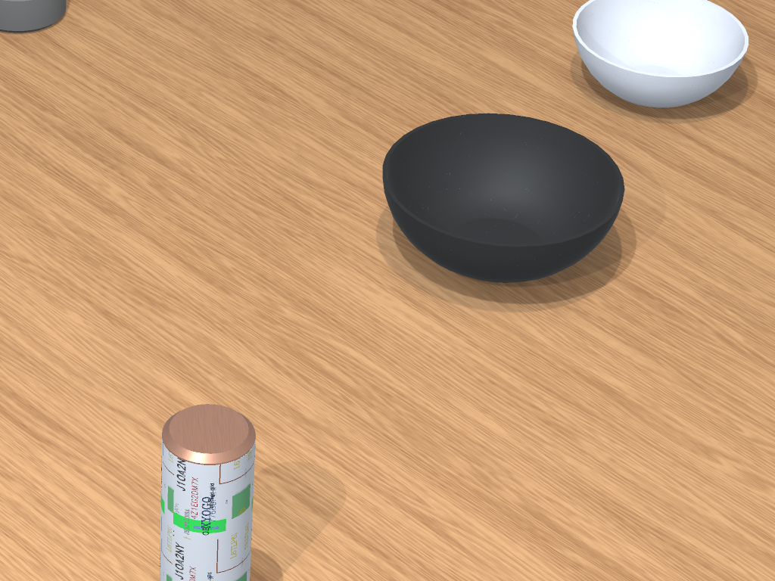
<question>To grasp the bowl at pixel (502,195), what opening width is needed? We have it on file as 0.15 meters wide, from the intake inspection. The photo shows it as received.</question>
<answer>0.15 meters</answer>
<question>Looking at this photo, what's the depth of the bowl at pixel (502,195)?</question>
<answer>approximately 1.72 meters</answer>
